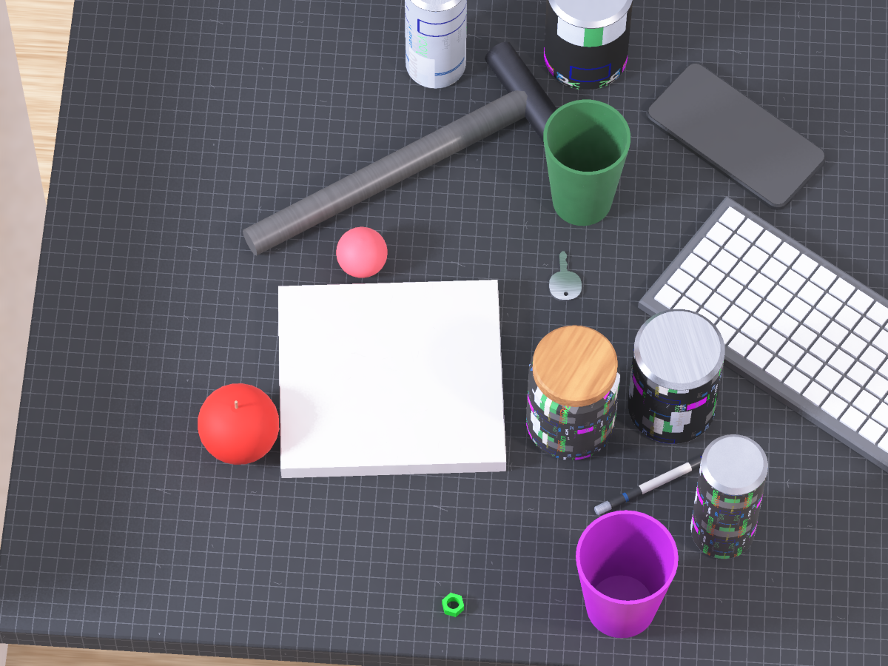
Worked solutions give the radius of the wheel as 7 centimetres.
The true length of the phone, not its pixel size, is 15 centimetres.
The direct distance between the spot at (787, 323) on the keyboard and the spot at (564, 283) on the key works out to 19 centimetres.
